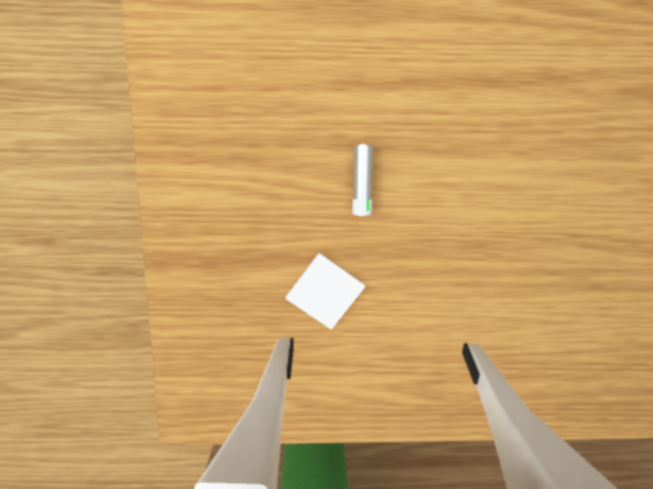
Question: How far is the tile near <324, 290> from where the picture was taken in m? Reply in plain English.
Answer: Estimated at 0.456 m.

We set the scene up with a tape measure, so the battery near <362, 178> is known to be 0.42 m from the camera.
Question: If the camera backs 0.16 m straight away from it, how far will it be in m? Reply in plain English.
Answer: It works out to 0.58 m.

